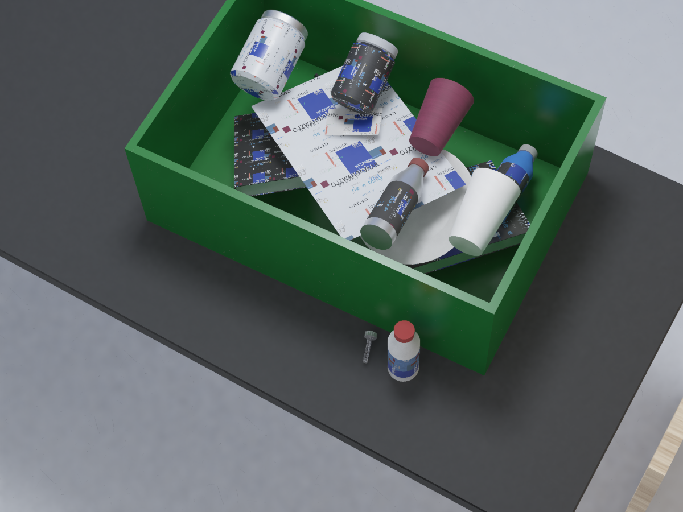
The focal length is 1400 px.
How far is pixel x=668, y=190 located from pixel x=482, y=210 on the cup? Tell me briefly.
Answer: My estimate is 0.4 m.
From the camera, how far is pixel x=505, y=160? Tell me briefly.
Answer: About 2.2 m from the camera.
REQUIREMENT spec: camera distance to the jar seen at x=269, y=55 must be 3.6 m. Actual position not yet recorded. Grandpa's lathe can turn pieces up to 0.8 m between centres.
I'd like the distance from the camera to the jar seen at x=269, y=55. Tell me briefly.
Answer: Looks like 2.1 m.
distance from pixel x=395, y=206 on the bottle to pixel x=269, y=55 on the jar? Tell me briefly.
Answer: That's roughly 0.3 m.
